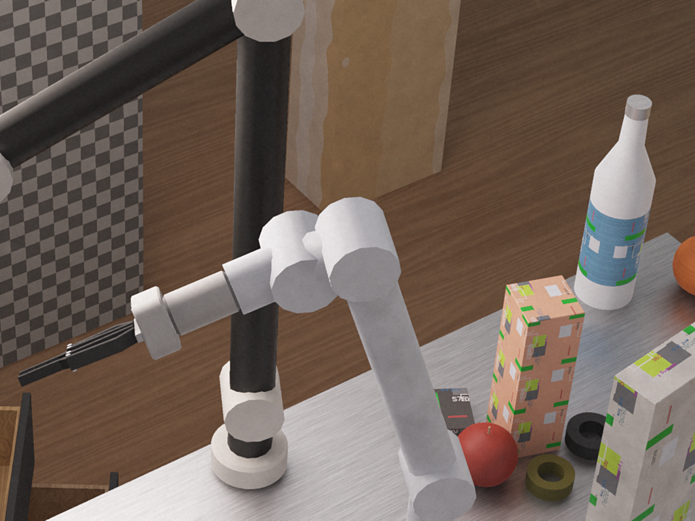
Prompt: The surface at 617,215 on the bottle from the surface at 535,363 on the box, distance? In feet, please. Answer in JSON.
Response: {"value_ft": 1}

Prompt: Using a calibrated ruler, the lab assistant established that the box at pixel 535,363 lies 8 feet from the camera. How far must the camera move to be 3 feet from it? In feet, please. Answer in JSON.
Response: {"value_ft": 5}

